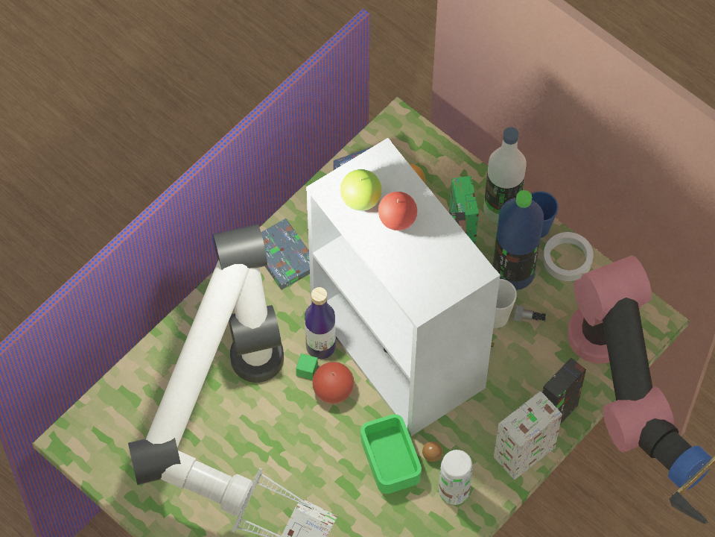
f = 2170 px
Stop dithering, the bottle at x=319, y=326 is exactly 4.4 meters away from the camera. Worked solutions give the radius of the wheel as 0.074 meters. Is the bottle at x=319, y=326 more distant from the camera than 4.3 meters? yes
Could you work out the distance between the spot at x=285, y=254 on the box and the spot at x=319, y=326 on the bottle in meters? 0.3 meters
